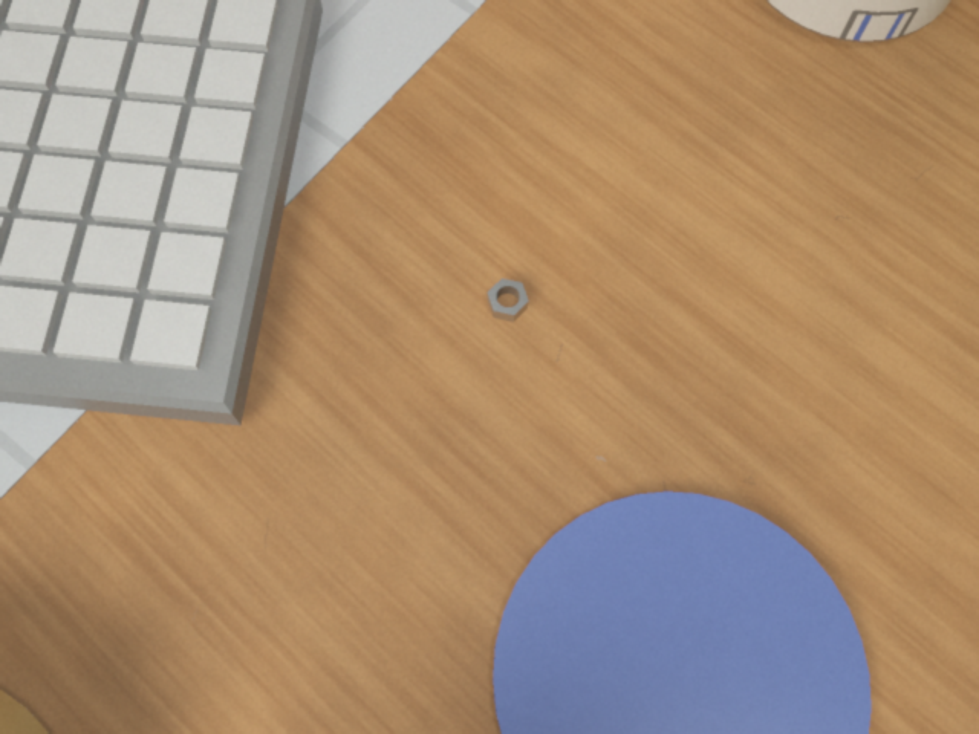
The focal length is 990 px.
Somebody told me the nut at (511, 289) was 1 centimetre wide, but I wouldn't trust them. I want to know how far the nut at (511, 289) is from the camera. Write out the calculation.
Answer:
Physical span ~ 1.0 cm
Opposite edges: (488, 300), (526, 300)
Span in the image = 526 - 488 = 38 px
Depth = focal length * physical span / span in the image = 990 * 1.0 / 38 = 26.1 cm
